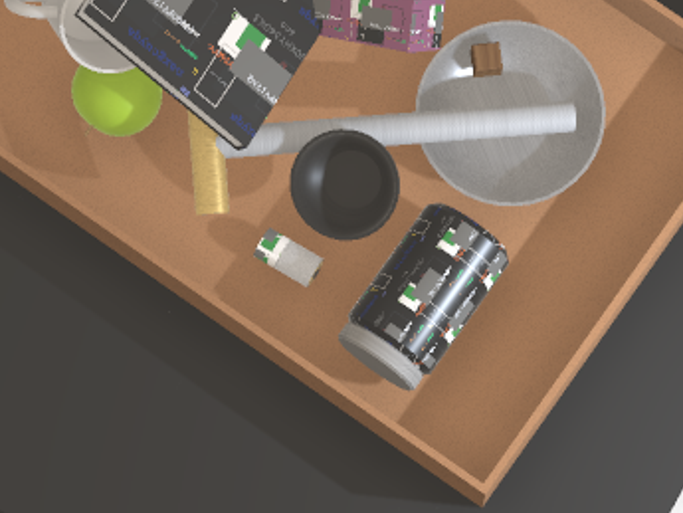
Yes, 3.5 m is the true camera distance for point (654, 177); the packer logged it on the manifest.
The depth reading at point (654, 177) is 3.5 m.
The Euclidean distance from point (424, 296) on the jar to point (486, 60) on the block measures 0.21 m.
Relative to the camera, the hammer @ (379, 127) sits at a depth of 3.44 m.
